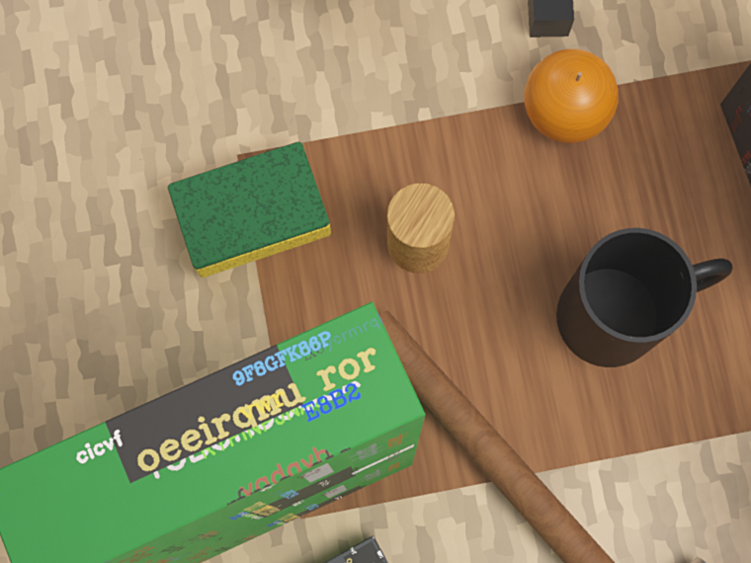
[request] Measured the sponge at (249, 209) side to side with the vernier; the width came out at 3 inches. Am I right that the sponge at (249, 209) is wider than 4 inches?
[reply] No.
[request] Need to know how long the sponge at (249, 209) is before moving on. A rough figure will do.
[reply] 4 inches.
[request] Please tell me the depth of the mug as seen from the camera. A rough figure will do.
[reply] 37 inches.
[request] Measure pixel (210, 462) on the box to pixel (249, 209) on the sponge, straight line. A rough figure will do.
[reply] 15 inches.
